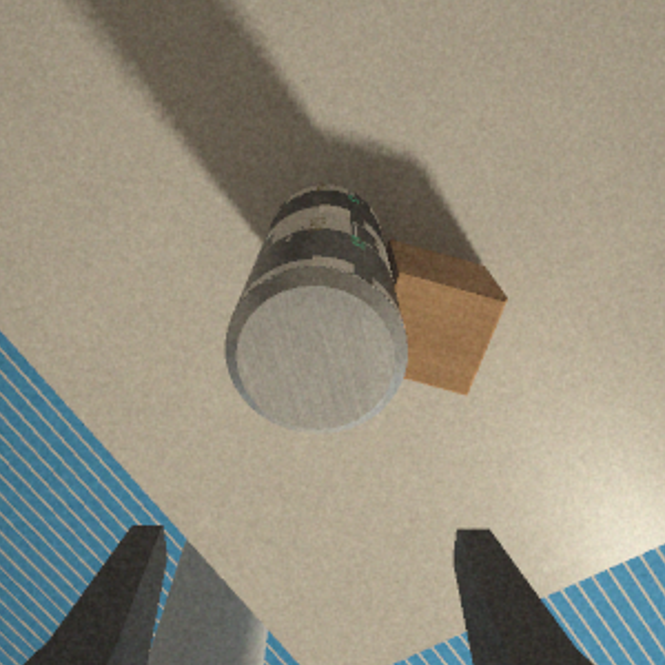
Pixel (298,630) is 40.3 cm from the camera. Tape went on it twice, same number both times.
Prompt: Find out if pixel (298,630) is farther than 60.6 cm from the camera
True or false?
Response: False

